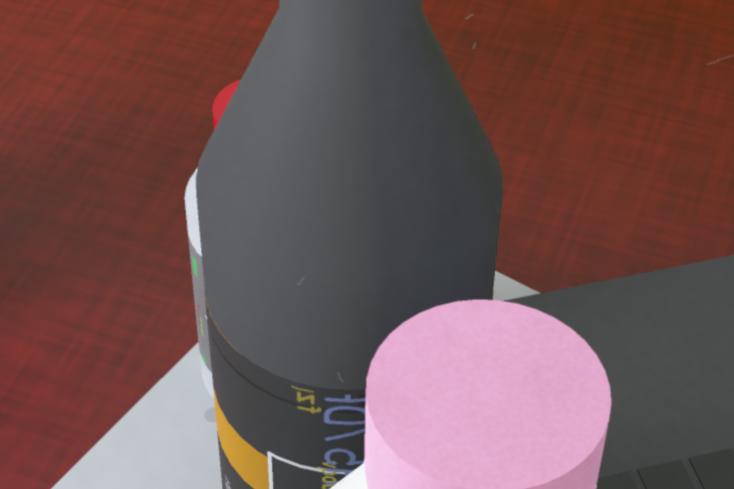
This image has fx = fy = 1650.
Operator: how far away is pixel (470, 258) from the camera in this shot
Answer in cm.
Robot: 39.2 cm
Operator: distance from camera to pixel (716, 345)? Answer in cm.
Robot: 59.9 cm
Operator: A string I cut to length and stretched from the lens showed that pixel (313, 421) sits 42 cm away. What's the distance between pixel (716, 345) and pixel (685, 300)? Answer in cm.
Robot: 2.4 cm
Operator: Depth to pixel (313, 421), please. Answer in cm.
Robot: 42 cm
